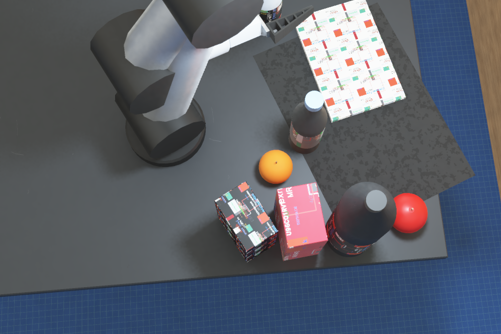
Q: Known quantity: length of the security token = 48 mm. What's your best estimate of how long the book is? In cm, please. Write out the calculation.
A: Depth ≈ 144.0 cm
Endpoints: (329, 7), (369, 110)
Span in pixels = sqrt((369 - 329)^2 + (110 - 7)^2) = 110 px
Focal length ≈ 740 px
Real span = depth * span in pixels / focal length = 144.0 * 110 / 740 = 21.4 cm
